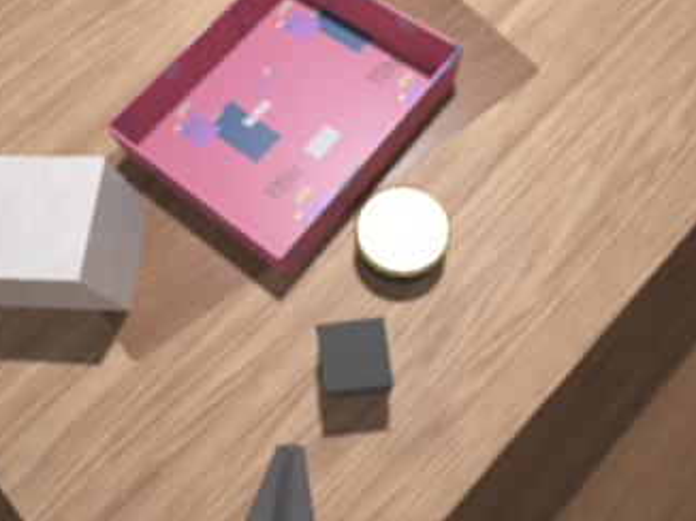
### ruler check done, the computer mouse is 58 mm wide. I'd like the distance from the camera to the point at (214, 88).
Roughly 541 mm.

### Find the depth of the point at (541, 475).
Estimated at 967 mm.

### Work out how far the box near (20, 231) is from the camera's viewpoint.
389 mm, roughly.

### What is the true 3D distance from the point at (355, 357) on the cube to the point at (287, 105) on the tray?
~288 mm

